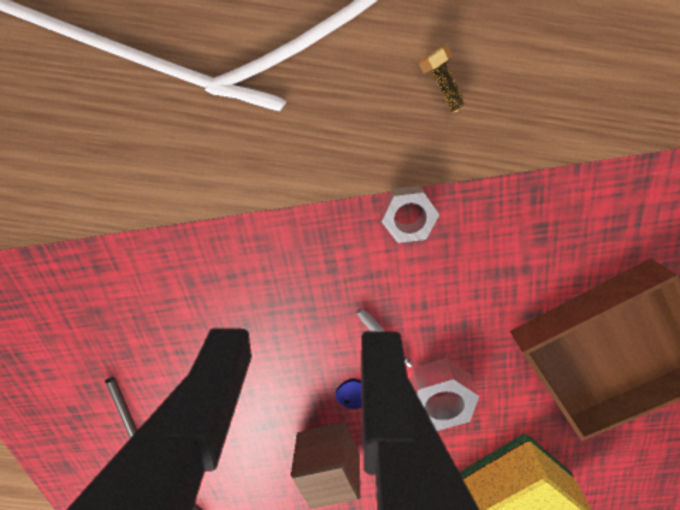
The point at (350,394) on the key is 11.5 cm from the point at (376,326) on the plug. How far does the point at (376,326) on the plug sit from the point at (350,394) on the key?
11.5 cm.
